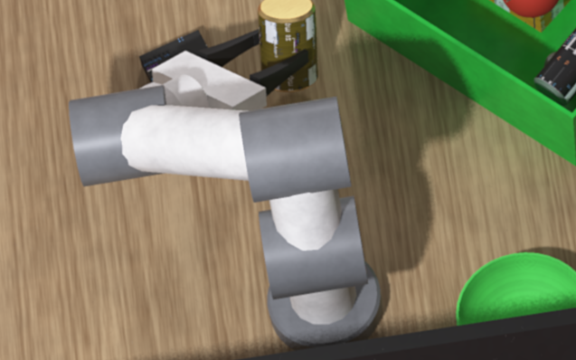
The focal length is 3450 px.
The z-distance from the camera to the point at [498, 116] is 4.46 m.
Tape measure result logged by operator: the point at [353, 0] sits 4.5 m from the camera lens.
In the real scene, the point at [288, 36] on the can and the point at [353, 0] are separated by 0.13 m, point to point.
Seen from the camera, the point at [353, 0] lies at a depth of 4.5 m.
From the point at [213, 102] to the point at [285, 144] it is 0.29 m.
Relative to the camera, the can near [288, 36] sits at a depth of 4.41 m.
